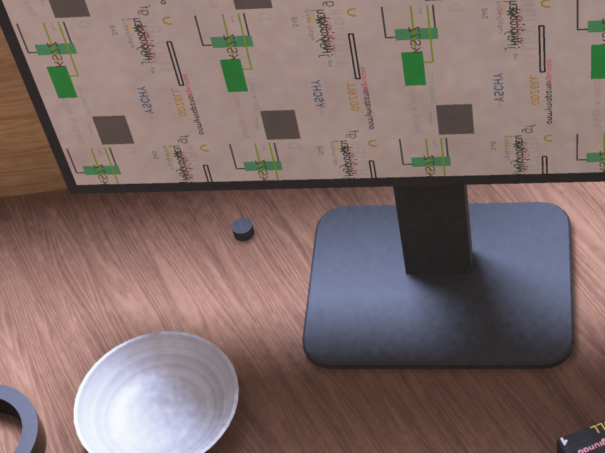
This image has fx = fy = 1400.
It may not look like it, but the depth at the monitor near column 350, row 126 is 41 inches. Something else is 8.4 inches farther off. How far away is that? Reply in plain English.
That would be 49.4 inches.
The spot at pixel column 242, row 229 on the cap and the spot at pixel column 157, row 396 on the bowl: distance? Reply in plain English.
I get 7.1 inches.
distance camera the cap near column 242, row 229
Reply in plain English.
Depth: 49.1 inches.
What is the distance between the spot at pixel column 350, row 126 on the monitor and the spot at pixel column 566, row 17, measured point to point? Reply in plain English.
It comes to 7.4 inches.
